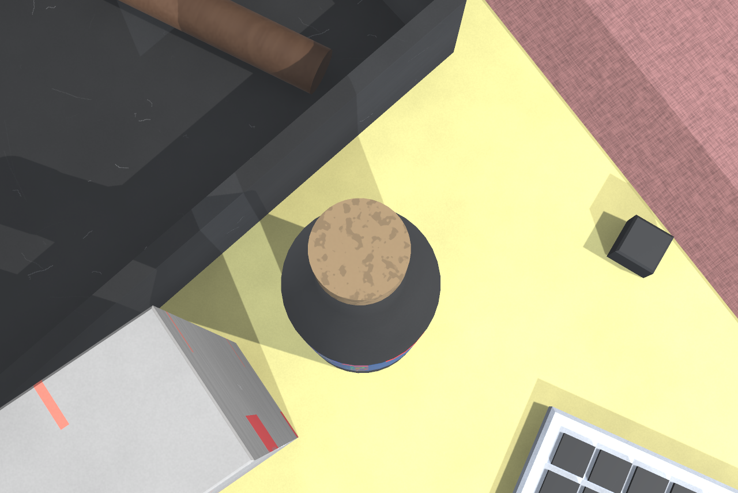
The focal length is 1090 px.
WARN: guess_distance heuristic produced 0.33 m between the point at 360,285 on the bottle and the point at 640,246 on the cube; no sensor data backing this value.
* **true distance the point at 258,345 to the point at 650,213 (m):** 0.21
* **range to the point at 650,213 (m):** 0.55
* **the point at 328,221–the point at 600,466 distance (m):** 0.26
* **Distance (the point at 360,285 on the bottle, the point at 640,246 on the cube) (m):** 0.25
